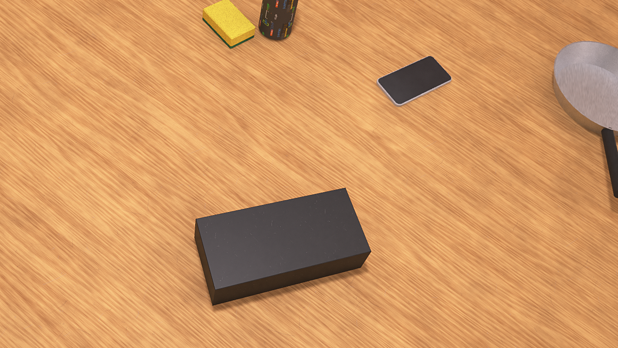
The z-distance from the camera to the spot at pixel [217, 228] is 911 millimeters.
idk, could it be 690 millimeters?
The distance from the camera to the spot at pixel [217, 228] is 911 millimeters.
